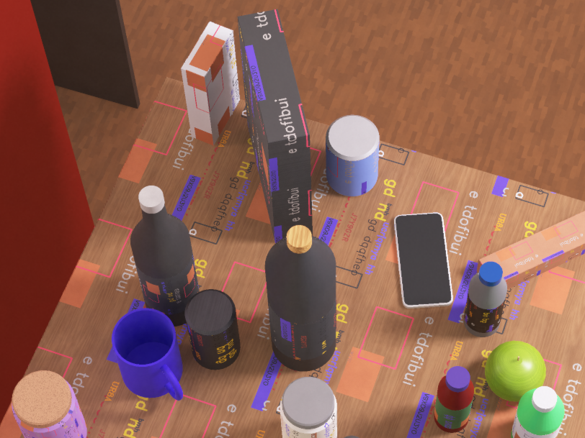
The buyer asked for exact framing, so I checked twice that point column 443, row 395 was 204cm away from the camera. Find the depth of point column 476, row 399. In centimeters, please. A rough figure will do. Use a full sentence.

Relative to the camera, point column 476, row 399 sits at a depth of 215cm.

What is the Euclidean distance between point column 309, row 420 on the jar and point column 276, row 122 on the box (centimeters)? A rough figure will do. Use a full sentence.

Taking depth into account, point column 309, row 420 on the jar and point column 276, row 122 on the box are 38cm apart.

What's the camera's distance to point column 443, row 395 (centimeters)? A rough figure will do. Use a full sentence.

In camera coordinates, point column 443, row 395 has a depth of 204cm.

